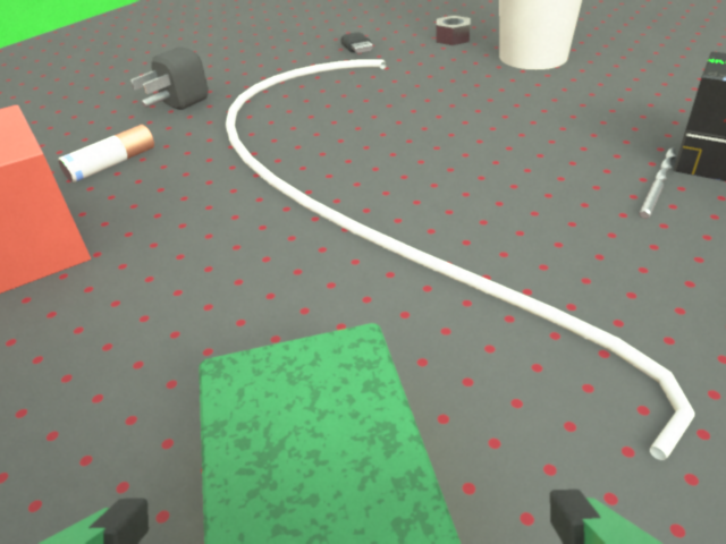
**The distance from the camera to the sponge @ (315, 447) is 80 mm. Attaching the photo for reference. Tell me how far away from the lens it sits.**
80 mm

